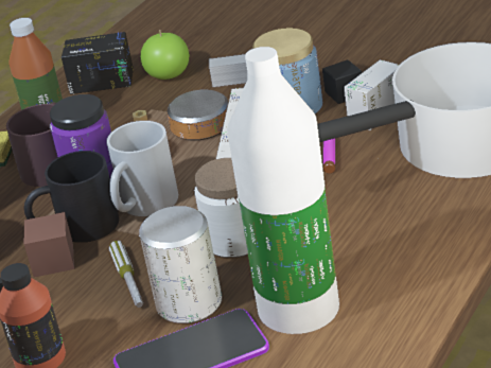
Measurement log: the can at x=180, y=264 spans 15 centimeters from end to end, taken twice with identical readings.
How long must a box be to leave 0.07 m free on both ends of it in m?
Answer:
0.29 m
